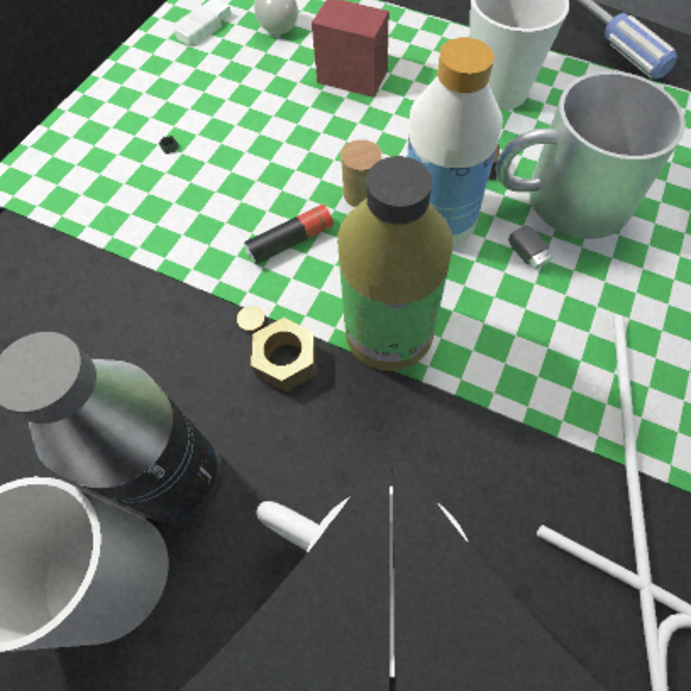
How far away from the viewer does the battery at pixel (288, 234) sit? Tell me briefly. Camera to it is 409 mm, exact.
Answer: The battery at pixel (288, 234) has a depth from the camera of 409 mm.
